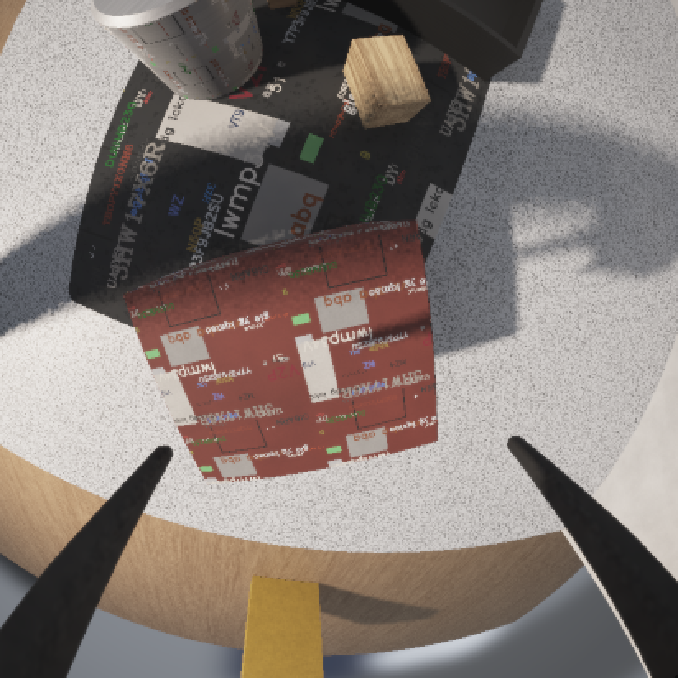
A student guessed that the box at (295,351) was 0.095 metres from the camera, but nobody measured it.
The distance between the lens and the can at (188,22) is 0.073 metres.
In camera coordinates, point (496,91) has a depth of 0.177 metres.
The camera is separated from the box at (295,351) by 0.126 metres.
